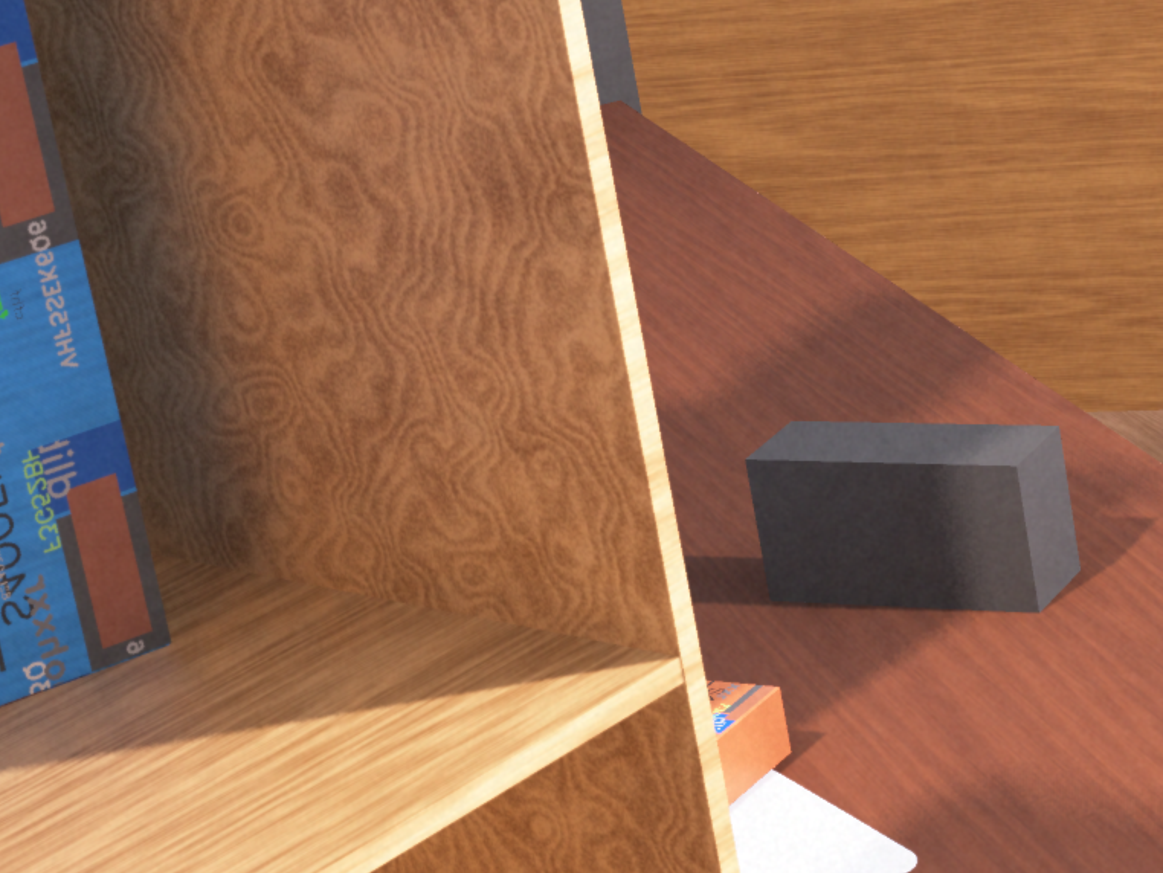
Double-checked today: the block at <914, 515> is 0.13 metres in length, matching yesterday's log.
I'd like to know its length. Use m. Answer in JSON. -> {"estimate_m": 0.13}
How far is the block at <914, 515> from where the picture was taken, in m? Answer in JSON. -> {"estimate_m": 1.55}
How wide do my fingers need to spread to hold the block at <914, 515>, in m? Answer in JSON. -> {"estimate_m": 0.07}
